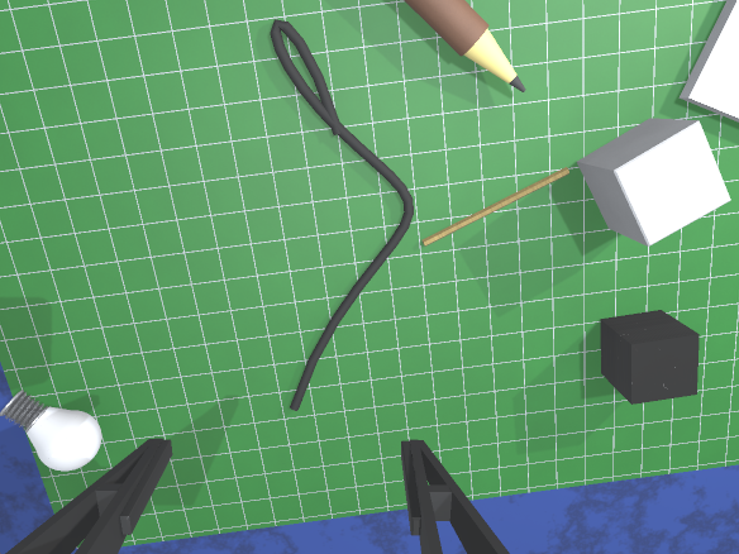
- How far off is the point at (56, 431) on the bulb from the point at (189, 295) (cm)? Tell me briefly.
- Close to 10 centimeters.
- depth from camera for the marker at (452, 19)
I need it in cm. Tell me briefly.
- Maybe 25.1 centimeters.
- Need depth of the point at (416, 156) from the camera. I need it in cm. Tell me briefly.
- Looks like 28.6 centimeters.
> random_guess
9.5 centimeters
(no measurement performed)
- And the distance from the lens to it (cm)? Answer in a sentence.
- It's roughly 28.6 centimeters from the lens.
